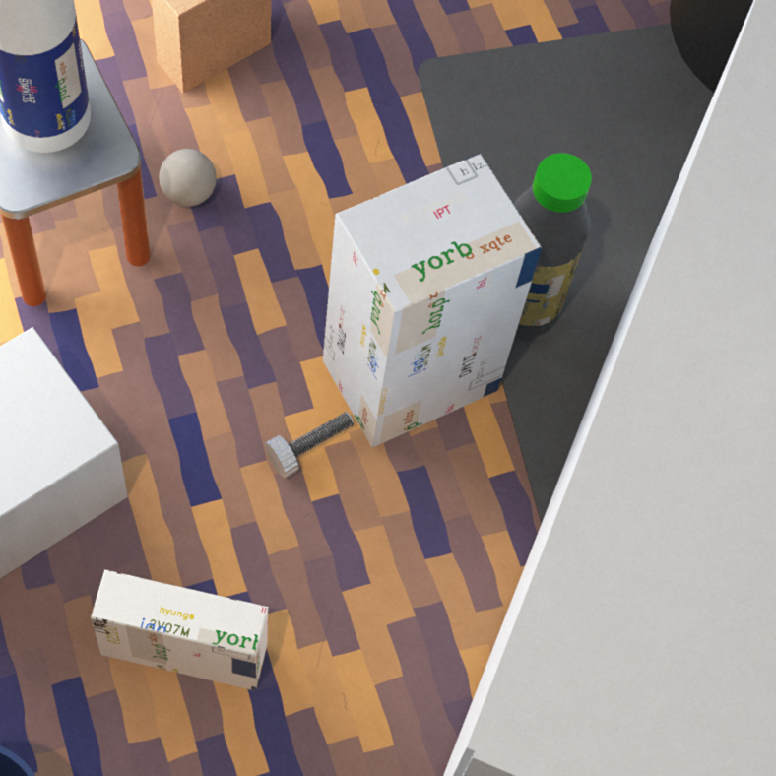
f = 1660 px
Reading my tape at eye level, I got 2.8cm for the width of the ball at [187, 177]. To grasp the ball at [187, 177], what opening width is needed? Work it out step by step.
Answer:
Physical size ≈ 2.8 cm (your figure)
Answer: 2.8 cm
